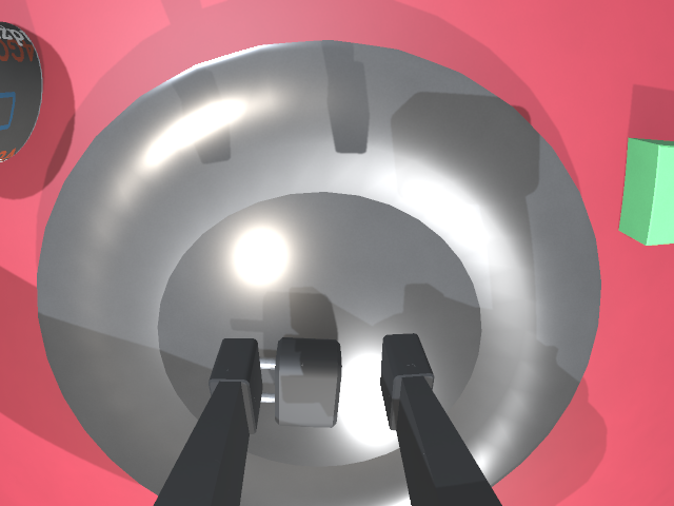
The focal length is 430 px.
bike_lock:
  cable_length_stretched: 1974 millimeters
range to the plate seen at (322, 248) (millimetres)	171
